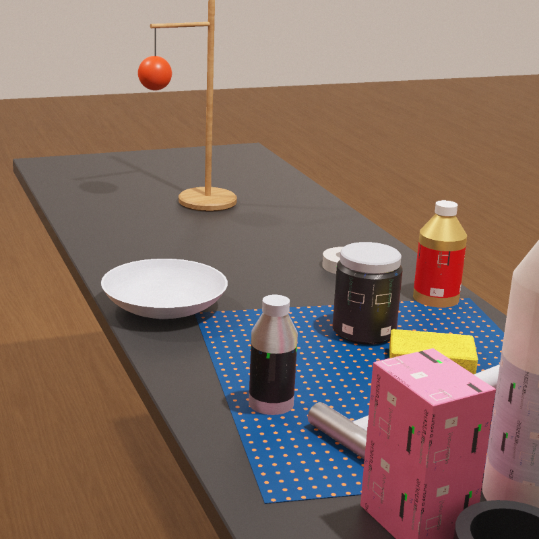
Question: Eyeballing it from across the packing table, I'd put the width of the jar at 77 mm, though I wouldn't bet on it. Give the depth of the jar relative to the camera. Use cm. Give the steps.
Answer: Real size ≈ 8.2 cm
Opposite edges: (335, 290), (399, 296)
Apparent size = sqrt((399 - 335)^2 + (296 - 290)^2) = 64 px
Focal length ≈ 1020 px
Depth = focal length * real size / apparent size = 1020 * 8.2 / 64 = 130.7 cm
